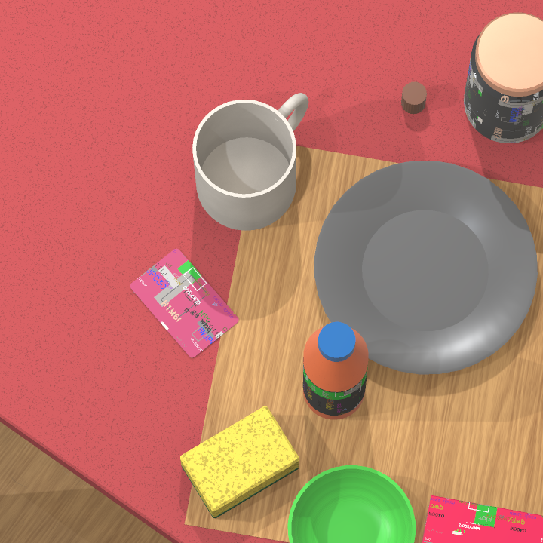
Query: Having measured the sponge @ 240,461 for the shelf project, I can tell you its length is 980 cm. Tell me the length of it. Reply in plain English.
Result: 980 cm can't be right. It looks like about 9 cm.
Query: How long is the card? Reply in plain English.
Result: It's about 9 cm long.
